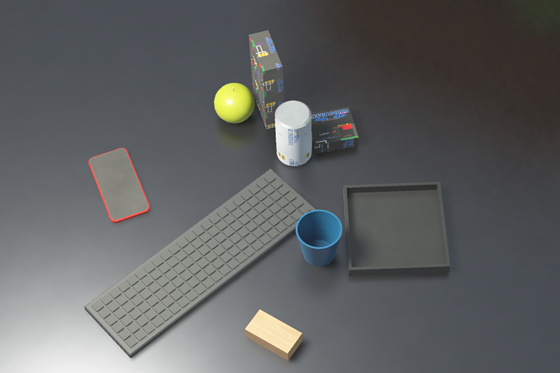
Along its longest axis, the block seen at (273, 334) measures 0.09 m.
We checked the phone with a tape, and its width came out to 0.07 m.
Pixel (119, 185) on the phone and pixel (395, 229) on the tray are 0.48 m apart.
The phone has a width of 0.07 m.
